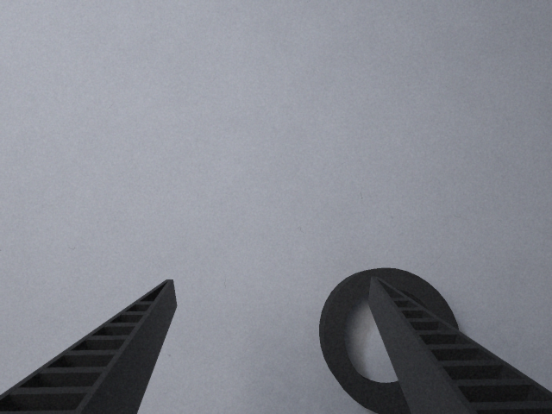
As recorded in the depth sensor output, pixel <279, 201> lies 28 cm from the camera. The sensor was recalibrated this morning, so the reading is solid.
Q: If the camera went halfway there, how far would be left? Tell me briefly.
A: Going by the figure you gave, it's 14 cm.
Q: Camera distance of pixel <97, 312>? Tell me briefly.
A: The distance between the lens and pixel <97, 312> is 25 cm.
